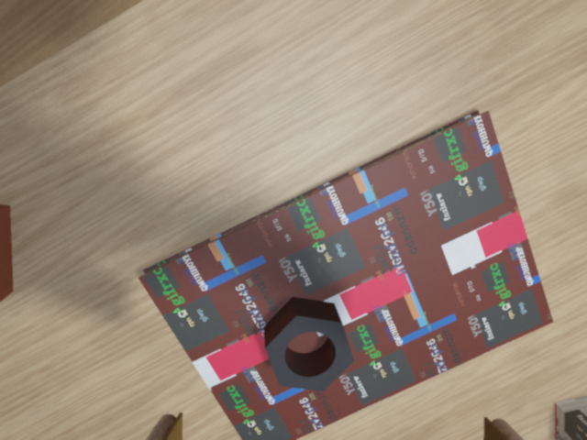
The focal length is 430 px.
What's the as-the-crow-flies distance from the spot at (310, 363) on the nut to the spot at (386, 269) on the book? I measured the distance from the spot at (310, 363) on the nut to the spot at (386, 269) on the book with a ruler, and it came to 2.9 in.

2.9 in

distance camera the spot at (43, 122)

9.1 in

